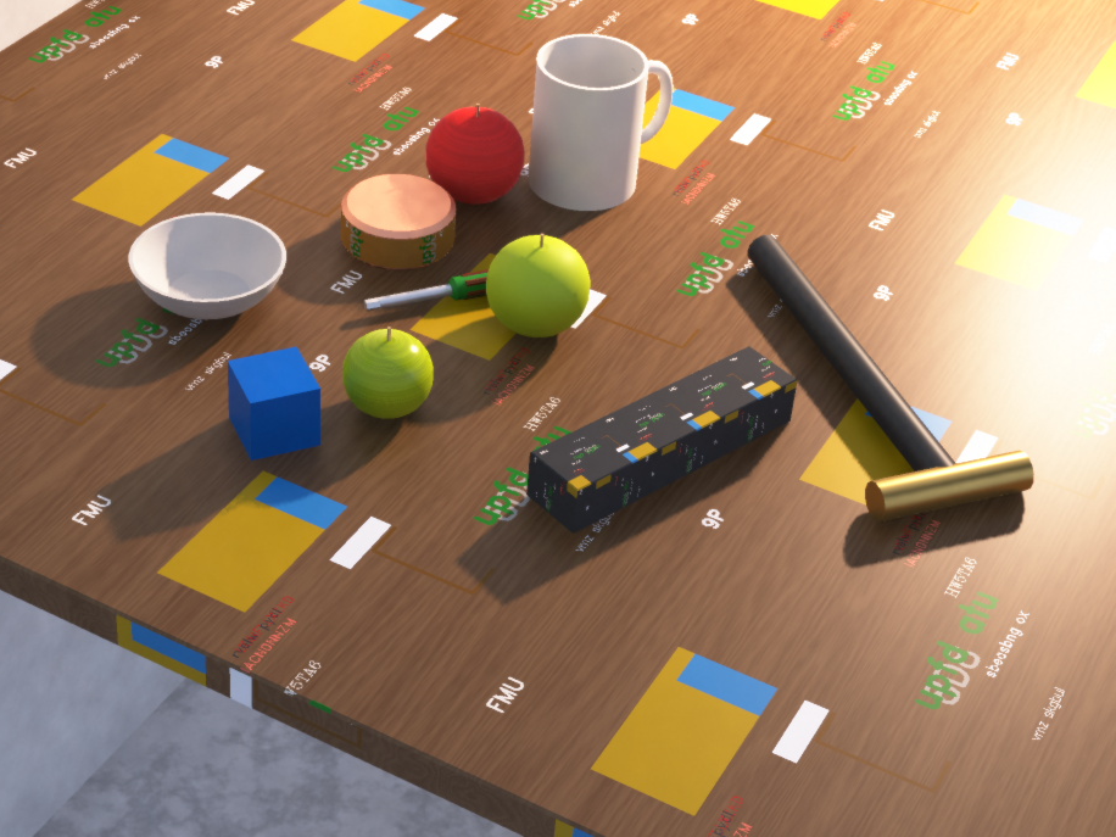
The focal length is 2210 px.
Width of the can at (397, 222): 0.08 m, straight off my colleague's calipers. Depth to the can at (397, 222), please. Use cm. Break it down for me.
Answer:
Physical size ~ 8.0 cm (from the question)
Endpoints: (341, 222), (455, 222)
Apparent size = 455 - 341 = 114 px
Distance = focal length * physical size / apparent size = 2210 * 8.0 / 114 = 155.1 cm
